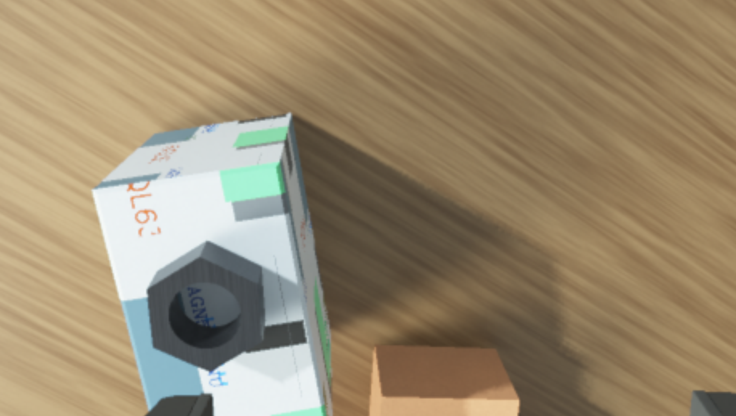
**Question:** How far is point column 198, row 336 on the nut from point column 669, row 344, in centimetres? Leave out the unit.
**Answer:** 14.2

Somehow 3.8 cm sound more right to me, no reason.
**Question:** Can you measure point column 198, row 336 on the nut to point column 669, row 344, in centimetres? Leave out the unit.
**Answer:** 14.2

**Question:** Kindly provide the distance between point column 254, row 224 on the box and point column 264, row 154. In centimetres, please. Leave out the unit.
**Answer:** 1.5

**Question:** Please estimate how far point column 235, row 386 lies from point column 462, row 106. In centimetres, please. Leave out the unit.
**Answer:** 9.3

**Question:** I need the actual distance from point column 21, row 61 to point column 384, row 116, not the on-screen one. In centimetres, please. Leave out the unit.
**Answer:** 8.8

